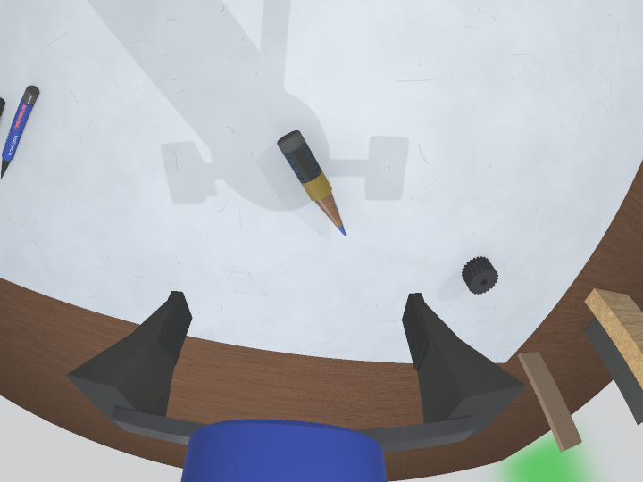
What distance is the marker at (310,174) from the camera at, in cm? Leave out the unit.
20.5
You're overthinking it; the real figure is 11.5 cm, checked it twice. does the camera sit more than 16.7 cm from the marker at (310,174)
no
